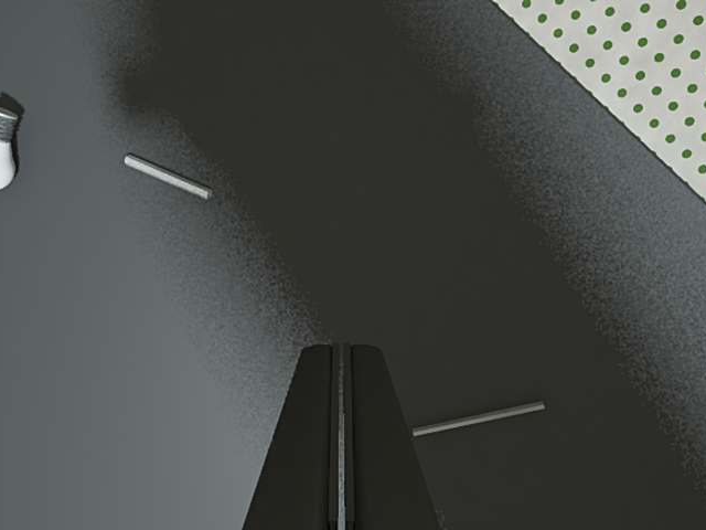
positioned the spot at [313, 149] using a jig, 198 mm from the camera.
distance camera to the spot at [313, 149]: 198 mm
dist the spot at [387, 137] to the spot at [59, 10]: 174 mm
